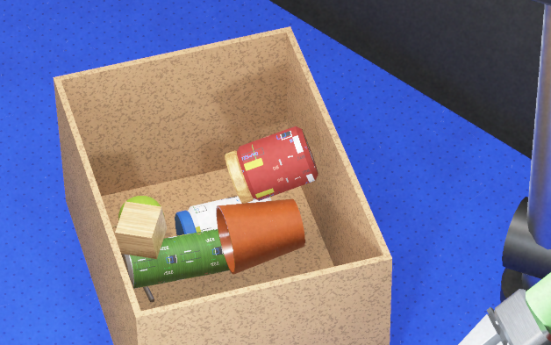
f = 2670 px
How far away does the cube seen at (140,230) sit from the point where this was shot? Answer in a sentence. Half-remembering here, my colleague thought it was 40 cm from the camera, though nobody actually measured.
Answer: Measured from the camera, the cube seen at (140,230) is 315 cm away.
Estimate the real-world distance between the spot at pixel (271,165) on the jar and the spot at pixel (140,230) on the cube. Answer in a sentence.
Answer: In the real scene, the spot at pixel (271,165) on the jar and the spot at pixel (140,230) on the cube are separated by 17 cm, point to point.
